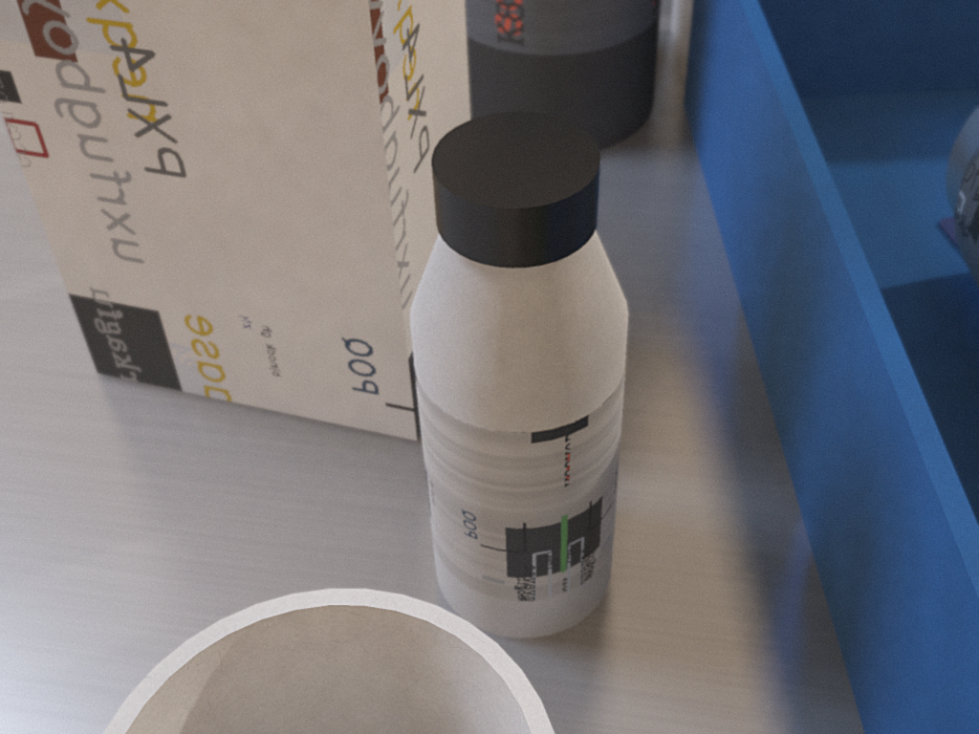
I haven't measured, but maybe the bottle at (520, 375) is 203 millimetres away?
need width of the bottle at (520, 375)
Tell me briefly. 41 millimetres, roughly.
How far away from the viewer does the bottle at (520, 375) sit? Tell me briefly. I'd say 220 millimetres.
